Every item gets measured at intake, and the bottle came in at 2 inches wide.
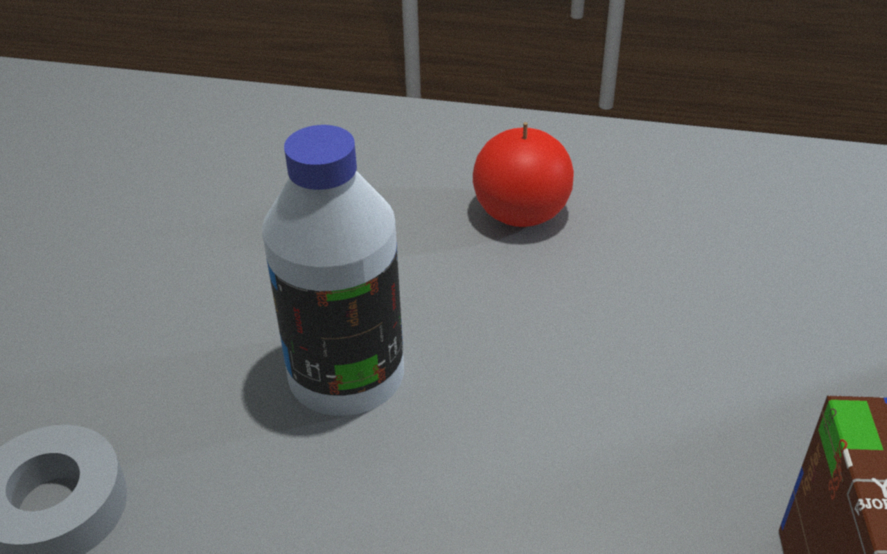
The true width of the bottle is 2 inches.
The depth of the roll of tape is 15 inches.
